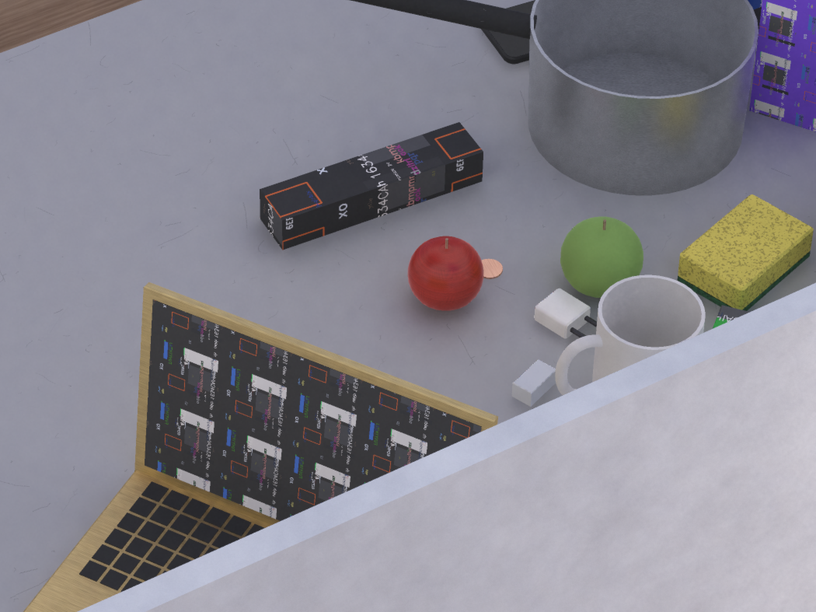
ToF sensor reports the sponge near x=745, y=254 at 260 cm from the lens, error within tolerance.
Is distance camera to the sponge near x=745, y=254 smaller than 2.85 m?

Yes.

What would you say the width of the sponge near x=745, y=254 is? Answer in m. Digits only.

0.07

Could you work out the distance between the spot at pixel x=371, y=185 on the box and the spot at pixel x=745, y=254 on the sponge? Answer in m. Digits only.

0.31

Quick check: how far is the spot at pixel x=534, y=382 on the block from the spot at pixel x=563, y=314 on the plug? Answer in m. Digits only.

0.08

